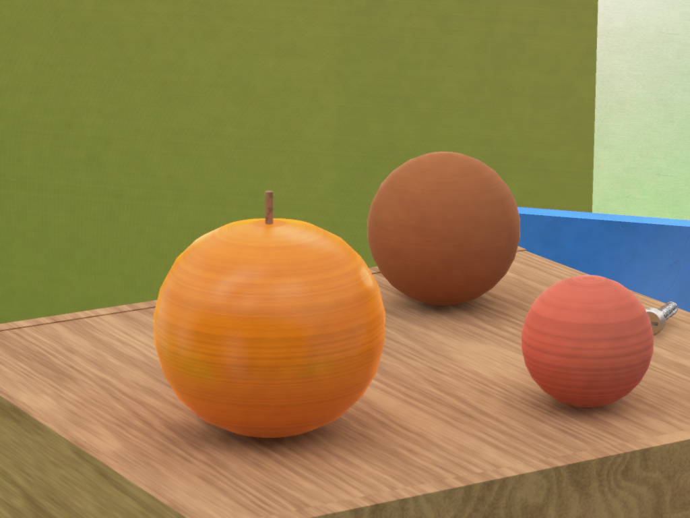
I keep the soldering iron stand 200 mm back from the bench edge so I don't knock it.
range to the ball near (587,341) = 798 mm
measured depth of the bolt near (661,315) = 900 mm
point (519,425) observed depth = 804 mm
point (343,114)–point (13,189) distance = 719 mm
